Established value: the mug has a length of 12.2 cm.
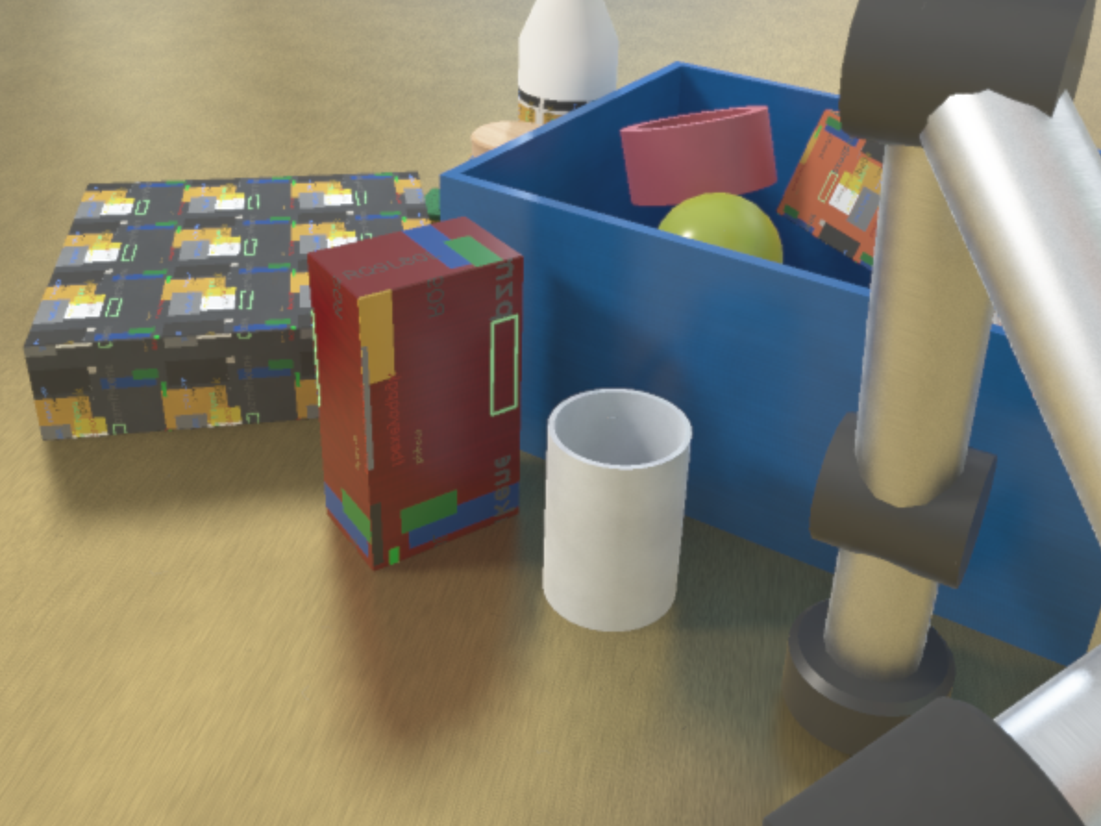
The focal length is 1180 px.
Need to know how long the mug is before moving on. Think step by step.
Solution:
Actual span = 12.2 cm, as given
No estimate is needed, so the answer is 12.2 cm.
